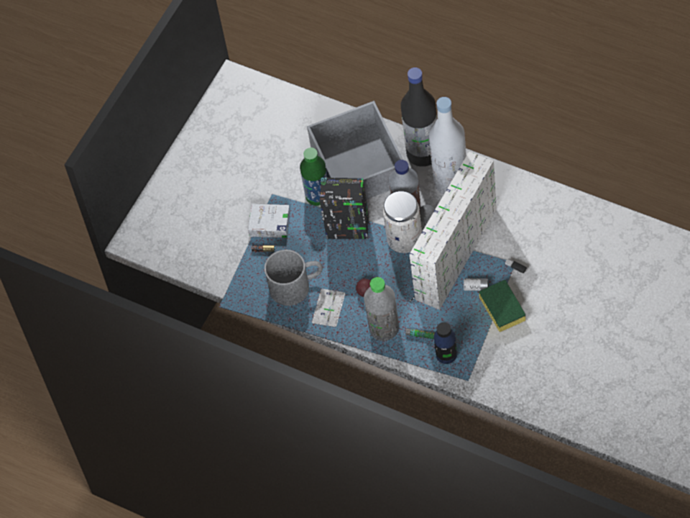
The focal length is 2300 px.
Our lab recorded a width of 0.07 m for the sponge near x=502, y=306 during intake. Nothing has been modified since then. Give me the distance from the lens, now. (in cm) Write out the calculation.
Physical size = 7.0 cm (your figure)
Opposite edges: (489, 313), (516, 298)
Size in pixels = √((516 - 489)² + (313 - 298)²) = 31 px
Distance from the camera = focal length · physical size / size in pixels = 2300 · 7.0 / 31 = 519.4 cm
